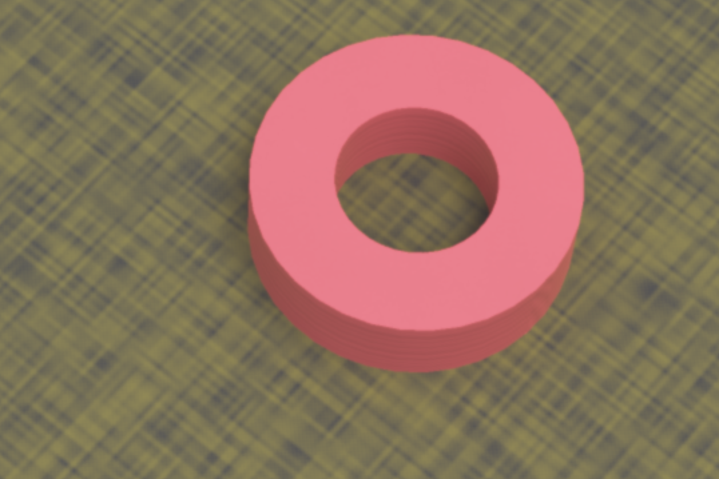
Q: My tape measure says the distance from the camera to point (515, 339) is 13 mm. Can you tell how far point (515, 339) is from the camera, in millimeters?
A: 13 mm can't be right. It looks like about 682 mm.
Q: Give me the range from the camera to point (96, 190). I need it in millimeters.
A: Looks like 693 mm.
